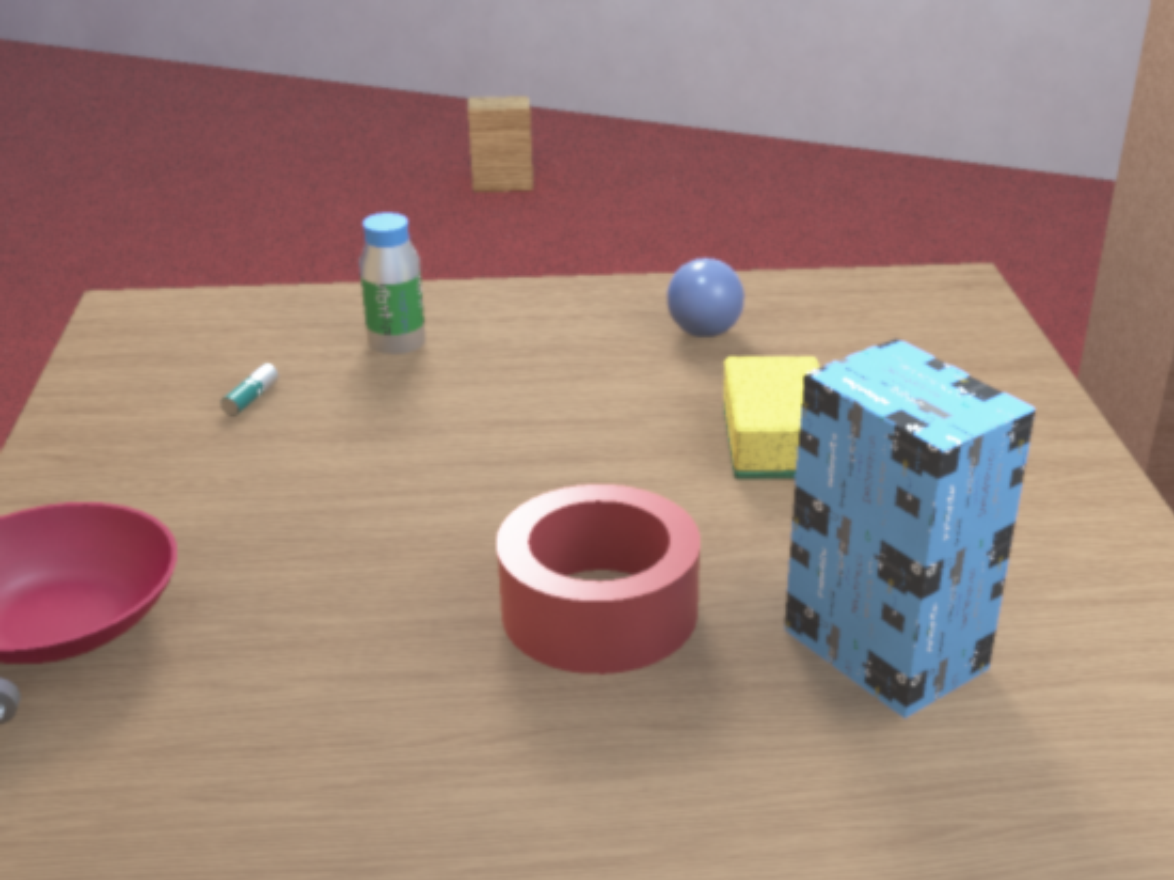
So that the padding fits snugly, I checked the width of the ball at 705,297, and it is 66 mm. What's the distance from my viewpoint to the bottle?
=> about 1204 mm
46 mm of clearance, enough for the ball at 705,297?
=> no
